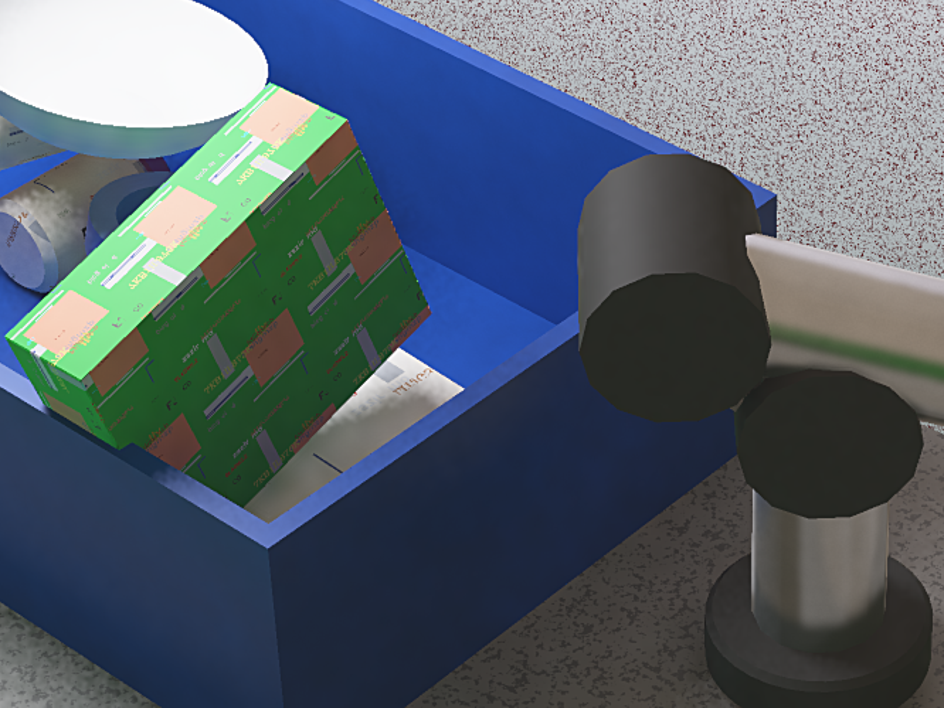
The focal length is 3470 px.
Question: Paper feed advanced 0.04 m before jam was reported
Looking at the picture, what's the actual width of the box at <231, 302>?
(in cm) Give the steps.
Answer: Distance ~ 182.6 cm
Endpoints: (103, 441), (373, 182)
Size in pixels = sqrt((373 - 103)**2 + (441 - 182)**2) = 374 px
True size = distance * size in pixels / focal length = 182.6 * 374 / 3470 = 19.7 cm
